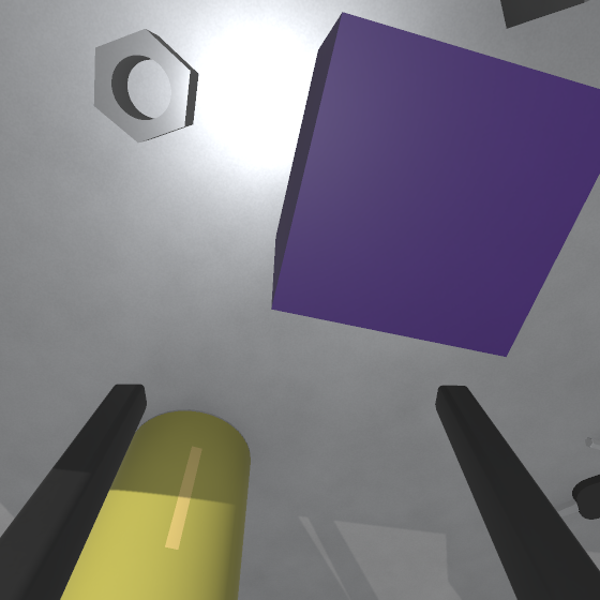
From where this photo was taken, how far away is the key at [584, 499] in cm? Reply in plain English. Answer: Somewhere near 21.1 centimetres.
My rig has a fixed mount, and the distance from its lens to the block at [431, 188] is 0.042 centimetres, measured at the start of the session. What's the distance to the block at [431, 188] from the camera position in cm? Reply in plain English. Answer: About 9 centimetres, going by the photo. Is 0.042 centimetres a typo?
